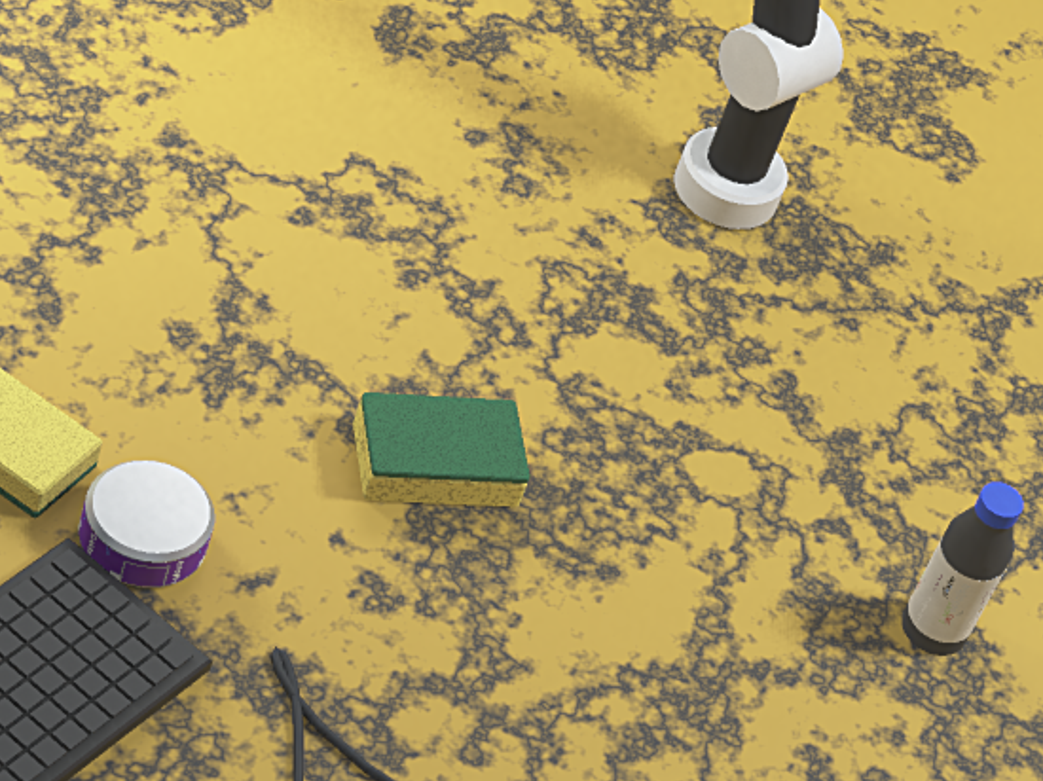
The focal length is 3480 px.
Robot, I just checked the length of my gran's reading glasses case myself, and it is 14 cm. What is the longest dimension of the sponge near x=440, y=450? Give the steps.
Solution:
Distance ≈ 238.2 cm
Endpoints: (358, 446), (525, 453)
Size in pixels = sqrt((525 - 358)^2 + (453 - 446)^2) = 167 px
Physical size = distance * size in pixels / focal length = 238.2 * 167 / 3480 = 11.4 cm
